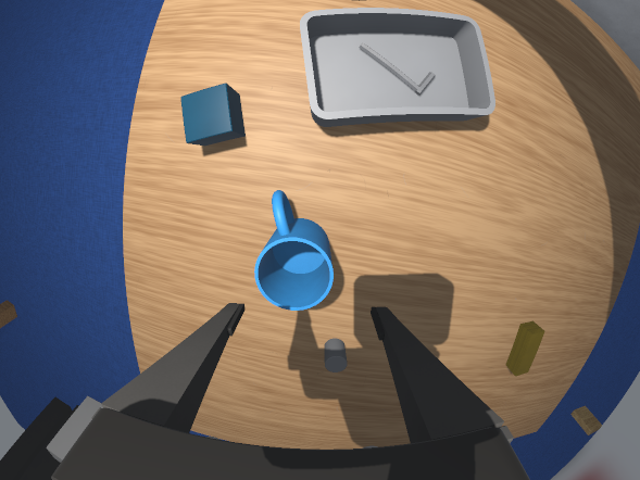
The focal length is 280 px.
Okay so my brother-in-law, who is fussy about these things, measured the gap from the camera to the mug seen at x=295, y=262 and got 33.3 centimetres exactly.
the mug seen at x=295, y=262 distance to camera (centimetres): 33.3
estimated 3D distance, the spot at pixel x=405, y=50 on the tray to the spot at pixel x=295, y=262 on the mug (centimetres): 29.5
